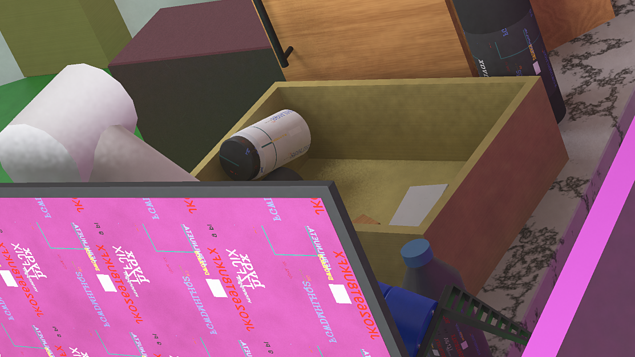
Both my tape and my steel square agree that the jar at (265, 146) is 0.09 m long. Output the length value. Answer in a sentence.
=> The overall length of the jar at (265, 146) works out to 0.09 m.
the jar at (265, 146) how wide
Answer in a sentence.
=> The true width of the jar at (265, 146) is 0.04 m.
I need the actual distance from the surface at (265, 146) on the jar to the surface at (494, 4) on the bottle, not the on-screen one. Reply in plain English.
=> Straight-line distance, the surface at (265, 146) on the jar to the surface at (494, 4) on the bottle: 0.24 m.
